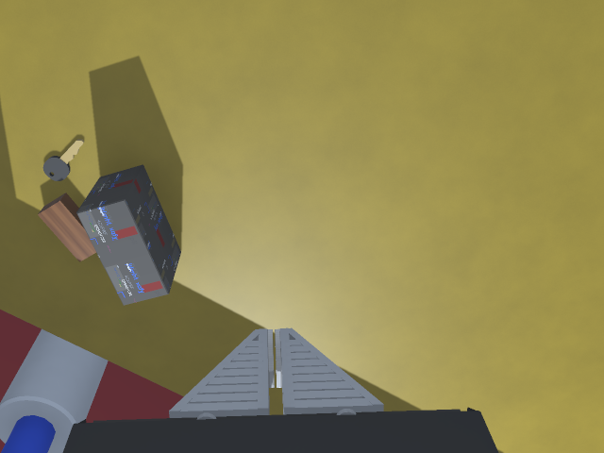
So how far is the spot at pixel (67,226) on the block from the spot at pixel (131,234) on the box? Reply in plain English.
I'd say 3.6 inches.
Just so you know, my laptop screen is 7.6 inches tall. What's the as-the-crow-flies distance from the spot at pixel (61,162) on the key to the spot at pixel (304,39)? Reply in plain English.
About 8.9 inches.
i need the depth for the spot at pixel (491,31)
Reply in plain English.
Close to 18.9 inches.
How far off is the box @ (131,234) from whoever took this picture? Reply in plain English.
I'd estimate 18.8 inches.
